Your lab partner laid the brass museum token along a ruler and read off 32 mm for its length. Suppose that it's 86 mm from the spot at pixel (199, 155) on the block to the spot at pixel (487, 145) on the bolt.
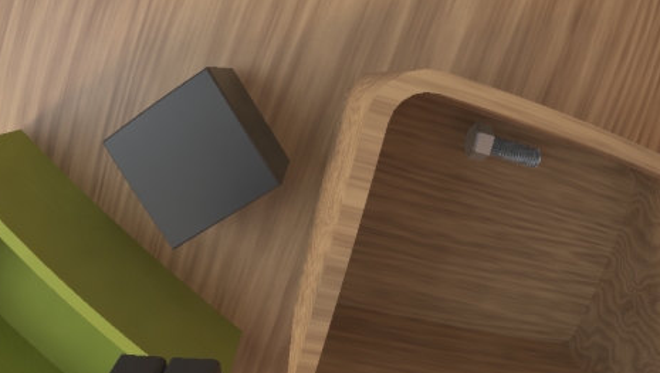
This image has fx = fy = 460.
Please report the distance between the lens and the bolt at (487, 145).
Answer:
139 mm
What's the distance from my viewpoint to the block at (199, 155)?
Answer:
115 mm
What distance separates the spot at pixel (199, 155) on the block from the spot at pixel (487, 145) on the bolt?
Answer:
86 mm
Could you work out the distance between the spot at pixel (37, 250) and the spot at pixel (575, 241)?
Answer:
182 mm
